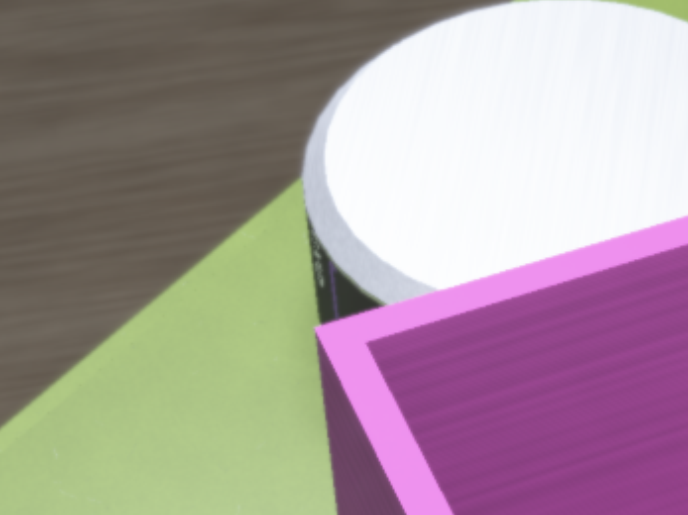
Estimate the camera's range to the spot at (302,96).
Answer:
~87.5 inches
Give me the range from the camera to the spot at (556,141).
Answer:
~16.9 inches
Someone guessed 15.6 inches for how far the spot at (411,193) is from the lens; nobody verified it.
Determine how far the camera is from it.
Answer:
~16.6 inches
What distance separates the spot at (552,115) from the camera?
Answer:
~17.1 inches
